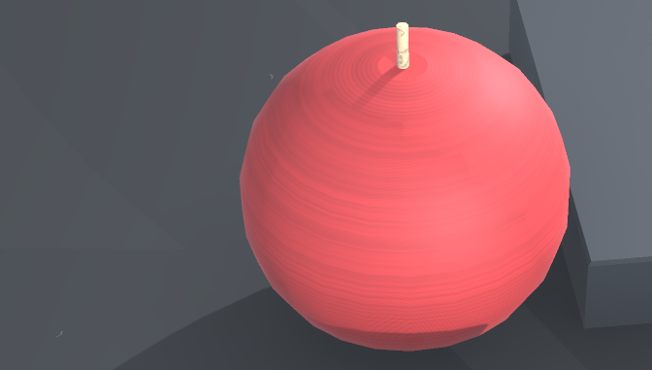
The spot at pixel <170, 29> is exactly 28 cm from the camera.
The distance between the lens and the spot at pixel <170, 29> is 28 cm.
